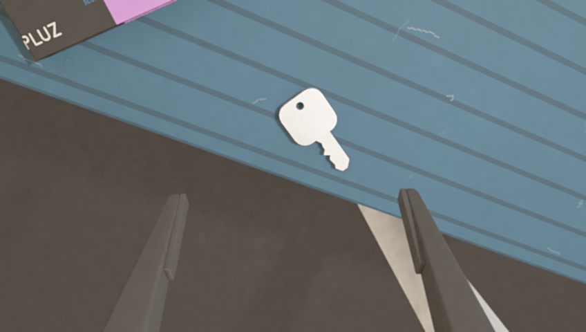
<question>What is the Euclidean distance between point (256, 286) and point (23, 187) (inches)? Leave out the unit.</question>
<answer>28</answer>
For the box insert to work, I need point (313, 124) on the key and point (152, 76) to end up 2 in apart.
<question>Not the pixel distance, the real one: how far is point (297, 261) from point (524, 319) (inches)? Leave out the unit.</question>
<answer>32</answer>
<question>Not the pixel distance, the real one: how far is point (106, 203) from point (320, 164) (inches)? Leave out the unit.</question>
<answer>44</answer>
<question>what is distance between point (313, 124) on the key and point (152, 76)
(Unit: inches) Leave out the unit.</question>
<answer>3</answer>
